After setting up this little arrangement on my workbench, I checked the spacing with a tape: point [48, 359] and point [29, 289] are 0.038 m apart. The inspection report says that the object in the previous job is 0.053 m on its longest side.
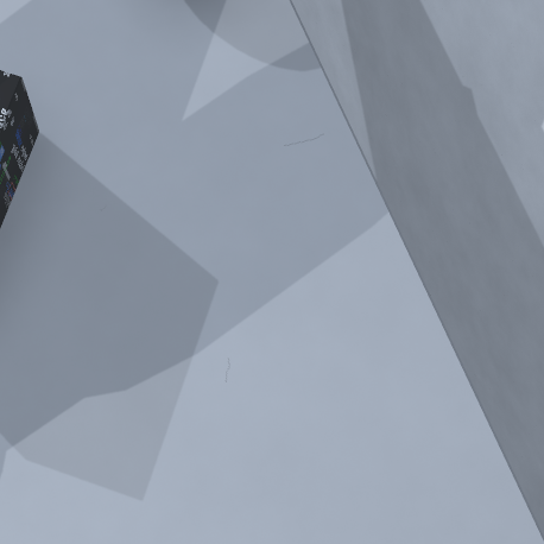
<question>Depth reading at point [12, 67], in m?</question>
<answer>0.549</answer>
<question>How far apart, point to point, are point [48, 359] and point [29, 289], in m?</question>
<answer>0.038</answer>
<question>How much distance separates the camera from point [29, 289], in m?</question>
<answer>0.521</answer>
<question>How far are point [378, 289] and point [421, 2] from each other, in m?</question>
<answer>0.292</answer>
